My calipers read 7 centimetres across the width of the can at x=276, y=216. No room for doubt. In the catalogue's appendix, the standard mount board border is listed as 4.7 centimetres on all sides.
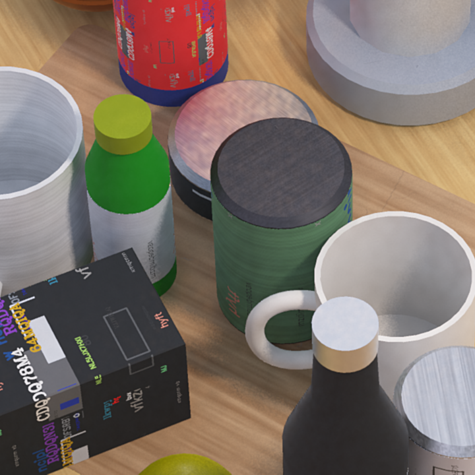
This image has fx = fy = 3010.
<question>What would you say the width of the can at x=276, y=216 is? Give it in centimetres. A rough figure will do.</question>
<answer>7 centimetres</answer>
